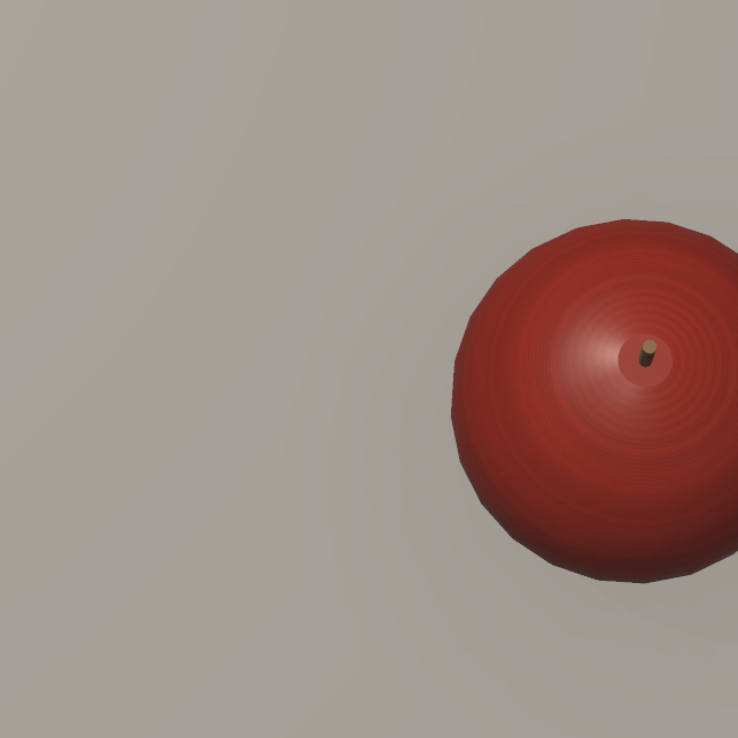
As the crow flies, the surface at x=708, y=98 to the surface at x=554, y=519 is 0.114 meters.
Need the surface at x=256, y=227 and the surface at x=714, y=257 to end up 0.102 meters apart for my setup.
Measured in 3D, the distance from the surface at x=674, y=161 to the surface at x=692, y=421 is 0.093 meters.
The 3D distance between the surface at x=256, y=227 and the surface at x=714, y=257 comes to 0.105 meters.
